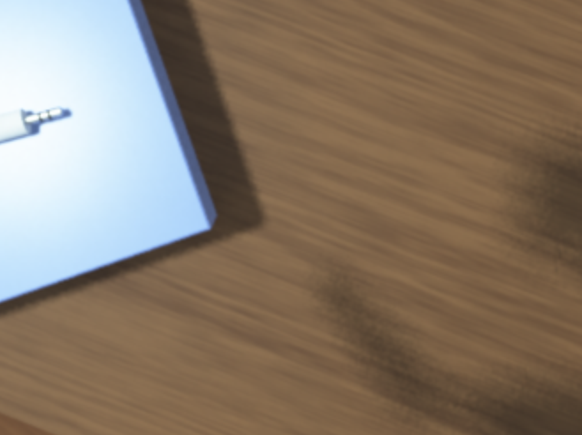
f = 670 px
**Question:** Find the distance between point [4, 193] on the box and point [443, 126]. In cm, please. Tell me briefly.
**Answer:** I'd say 18.7 centimeters.

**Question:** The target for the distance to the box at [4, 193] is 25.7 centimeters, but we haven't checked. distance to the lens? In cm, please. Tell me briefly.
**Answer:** That's 23.8 centimeters.

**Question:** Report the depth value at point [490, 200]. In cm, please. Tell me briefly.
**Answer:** Somewhere near 31.1 centimeters.

